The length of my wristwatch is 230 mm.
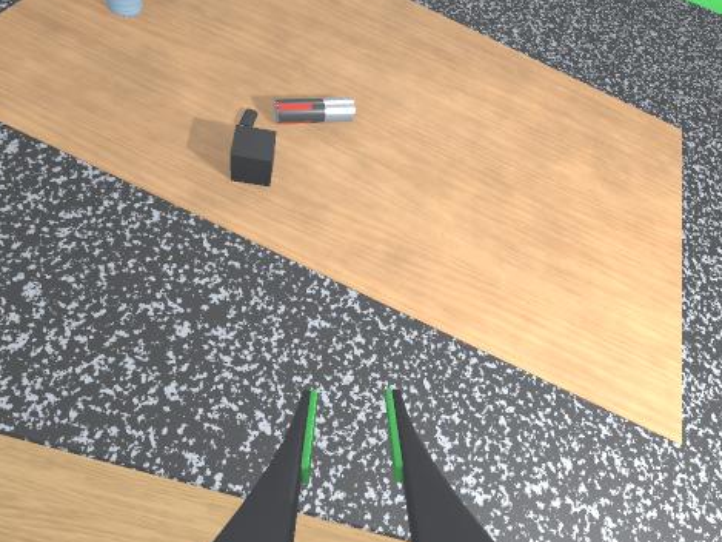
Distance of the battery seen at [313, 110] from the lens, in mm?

390

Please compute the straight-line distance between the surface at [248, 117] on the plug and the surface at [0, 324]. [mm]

237

